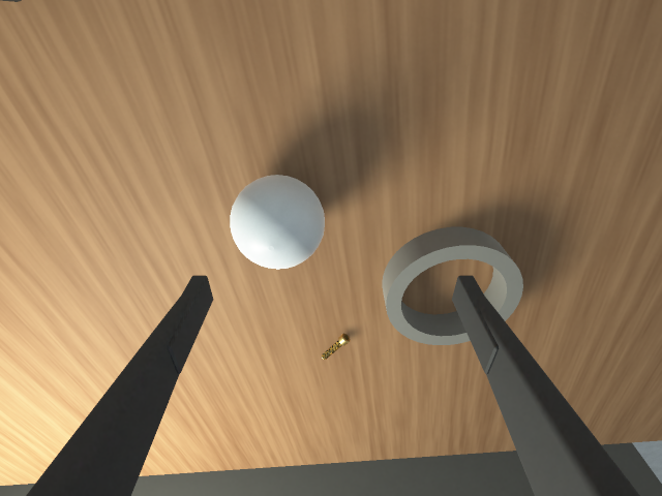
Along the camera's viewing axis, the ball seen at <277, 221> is 17.2 cm out.
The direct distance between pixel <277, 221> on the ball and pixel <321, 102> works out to 7.5 cm.
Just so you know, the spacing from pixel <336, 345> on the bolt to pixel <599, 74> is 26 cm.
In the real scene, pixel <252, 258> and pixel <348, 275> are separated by 9.4 cm, point to point.
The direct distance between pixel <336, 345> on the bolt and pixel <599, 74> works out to 26 cm.
